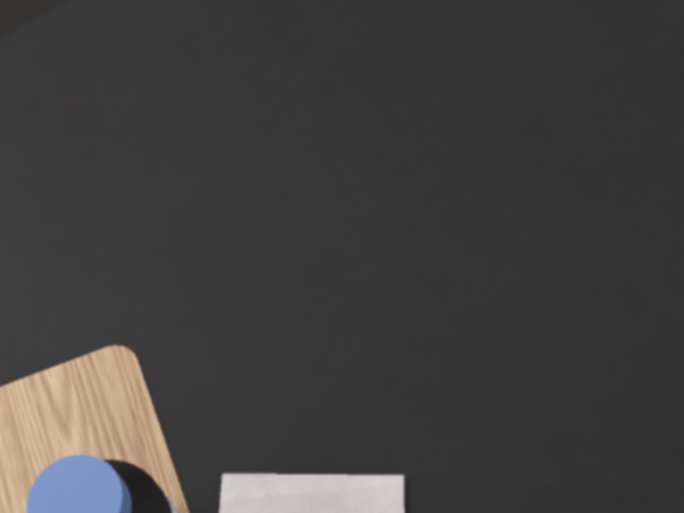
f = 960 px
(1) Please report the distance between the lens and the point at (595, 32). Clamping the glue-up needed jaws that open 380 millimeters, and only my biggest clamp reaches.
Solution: 533 millimeters.
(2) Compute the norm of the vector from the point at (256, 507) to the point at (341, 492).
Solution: 37 millimeters.
